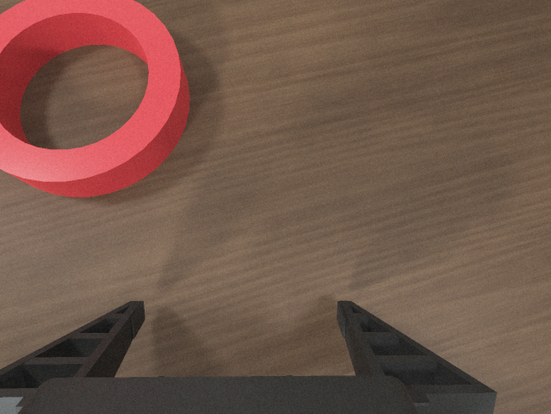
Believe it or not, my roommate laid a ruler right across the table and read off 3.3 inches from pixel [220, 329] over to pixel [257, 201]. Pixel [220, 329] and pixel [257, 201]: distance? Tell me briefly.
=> Straight line: 3.3 inches.
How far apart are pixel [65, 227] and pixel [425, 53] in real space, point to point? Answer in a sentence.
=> I get 11.2 inches.
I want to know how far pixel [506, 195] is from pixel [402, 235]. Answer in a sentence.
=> I get 3.1 inches.
